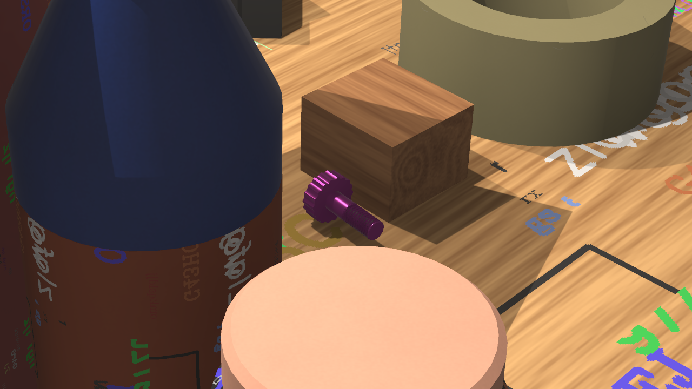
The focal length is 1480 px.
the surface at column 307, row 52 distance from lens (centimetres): 65.5
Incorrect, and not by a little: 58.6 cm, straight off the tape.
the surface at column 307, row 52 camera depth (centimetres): 58.6
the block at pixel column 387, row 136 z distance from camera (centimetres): 48.1
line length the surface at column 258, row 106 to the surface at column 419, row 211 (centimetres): 20.5
